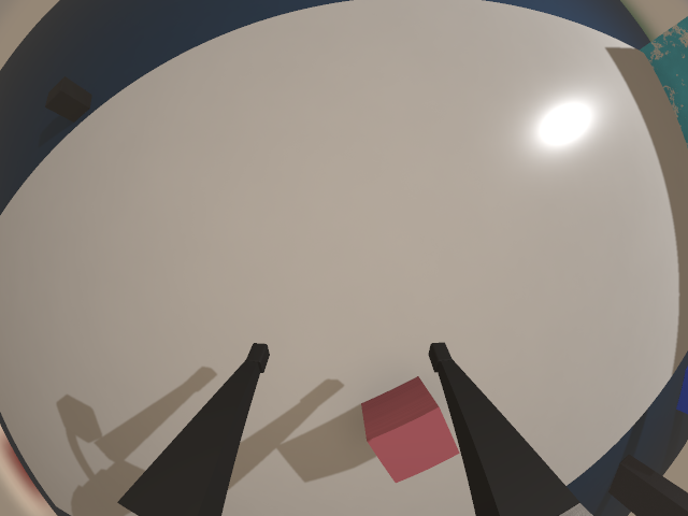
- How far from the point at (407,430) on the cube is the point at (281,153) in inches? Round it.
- 8 inches
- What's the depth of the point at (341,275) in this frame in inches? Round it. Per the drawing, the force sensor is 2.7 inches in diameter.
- 7 inches
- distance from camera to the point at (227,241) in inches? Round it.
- 7 inches
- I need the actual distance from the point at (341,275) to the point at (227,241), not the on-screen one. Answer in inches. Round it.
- 3 inches
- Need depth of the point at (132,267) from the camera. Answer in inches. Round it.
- 7 inches
